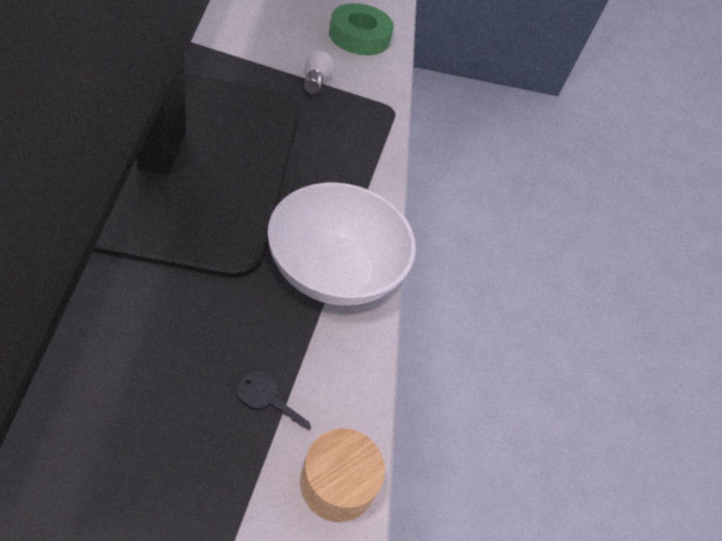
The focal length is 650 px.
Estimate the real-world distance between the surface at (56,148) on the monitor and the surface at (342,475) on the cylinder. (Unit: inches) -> 9.3
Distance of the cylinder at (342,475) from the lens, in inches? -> 14.9
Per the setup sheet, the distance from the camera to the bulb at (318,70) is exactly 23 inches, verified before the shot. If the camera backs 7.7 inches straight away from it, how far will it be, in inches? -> 30.7
